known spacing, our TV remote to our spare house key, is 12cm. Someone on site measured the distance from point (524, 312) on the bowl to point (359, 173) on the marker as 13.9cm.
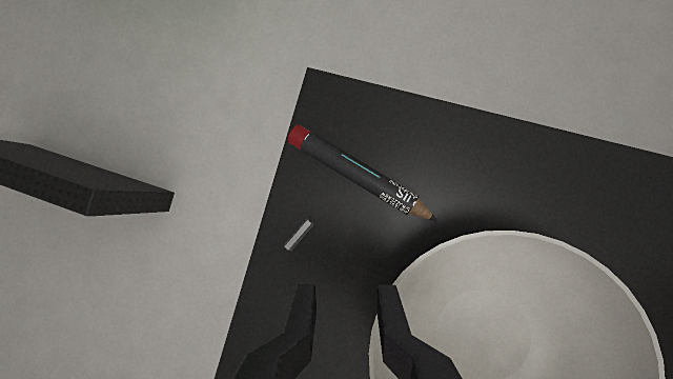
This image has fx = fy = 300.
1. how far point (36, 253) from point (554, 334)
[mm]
1570
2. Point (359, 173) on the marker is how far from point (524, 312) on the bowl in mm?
139
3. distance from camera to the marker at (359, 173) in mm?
200
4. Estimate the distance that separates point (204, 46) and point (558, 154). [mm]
1149
